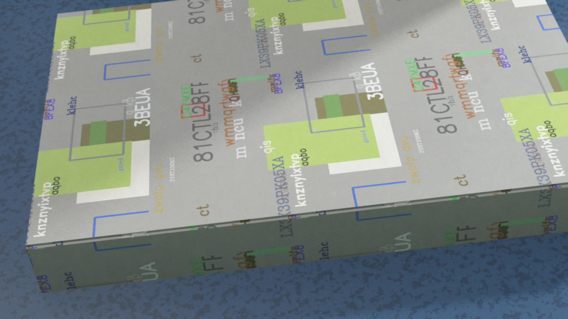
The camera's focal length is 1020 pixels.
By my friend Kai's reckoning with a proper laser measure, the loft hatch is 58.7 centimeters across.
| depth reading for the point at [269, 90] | 38 centimeters |
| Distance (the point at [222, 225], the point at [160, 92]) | 7.6 centimeters |
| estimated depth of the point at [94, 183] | 34.9 centimeters |
